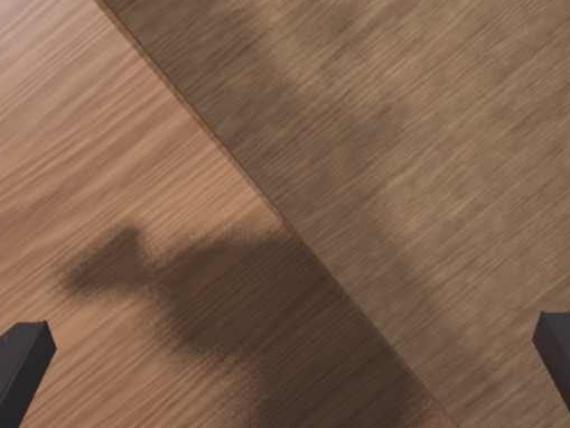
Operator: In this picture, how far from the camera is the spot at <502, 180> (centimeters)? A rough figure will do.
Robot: 143
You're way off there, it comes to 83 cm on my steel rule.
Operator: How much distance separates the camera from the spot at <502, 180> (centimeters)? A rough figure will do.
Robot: 83
